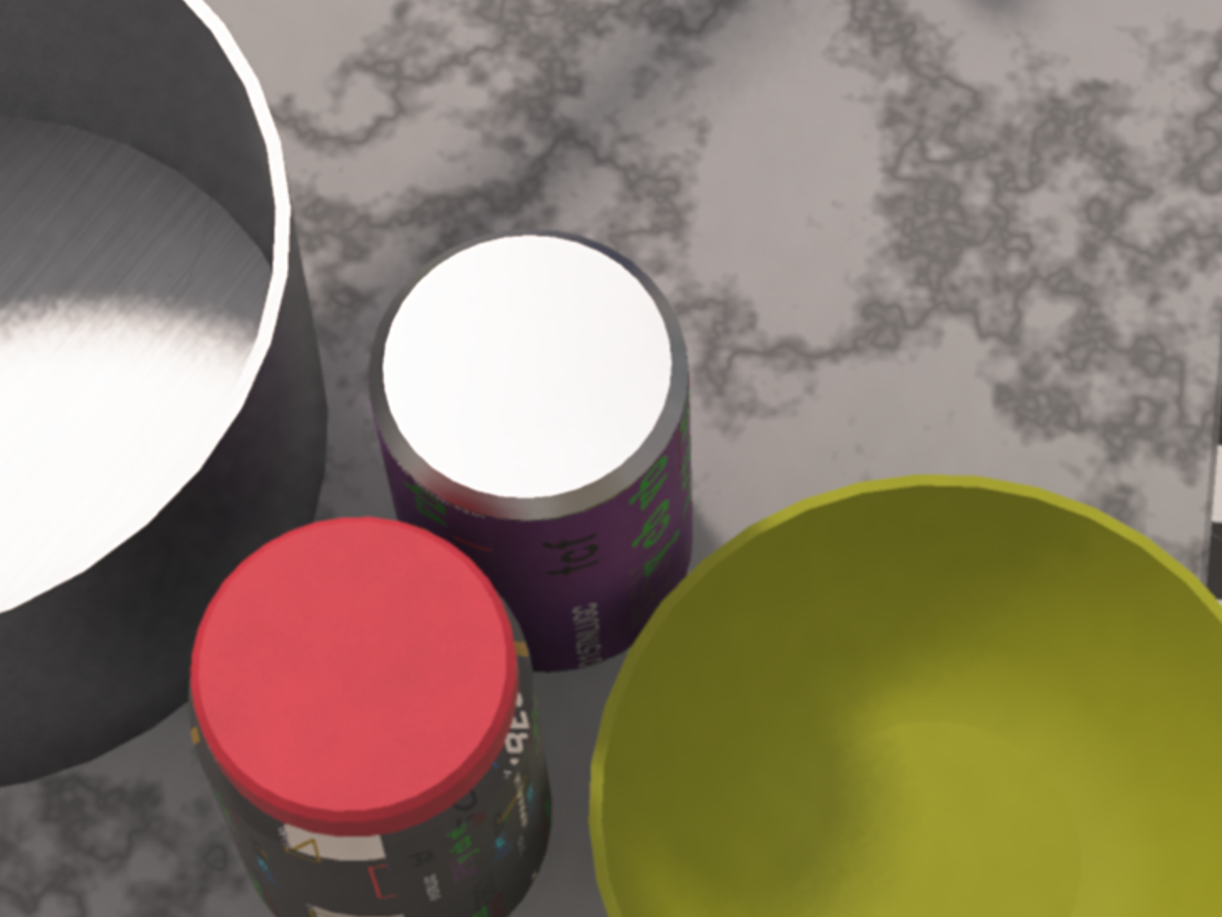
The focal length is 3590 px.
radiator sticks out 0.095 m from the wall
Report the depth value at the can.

0.82 m.

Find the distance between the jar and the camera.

It's roughly 0.787 m from the lens.

